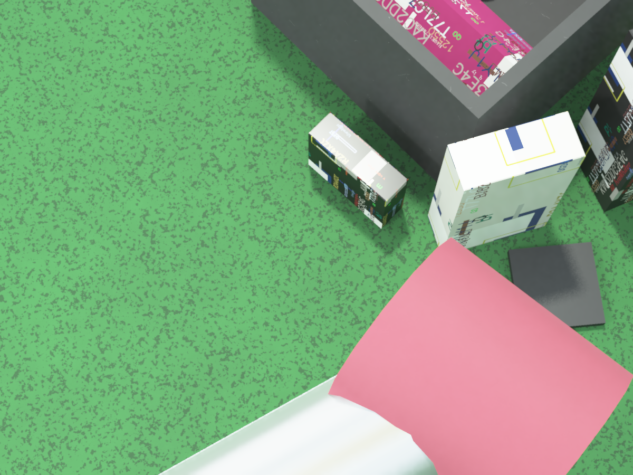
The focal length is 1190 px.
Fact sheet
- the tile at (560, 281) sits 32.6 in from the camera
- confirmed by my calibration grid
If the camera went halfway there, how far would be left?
16.3 in
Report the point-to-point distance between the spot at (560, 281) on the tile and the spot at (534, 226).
1.7 in
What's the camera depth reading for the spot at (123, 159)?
34 in
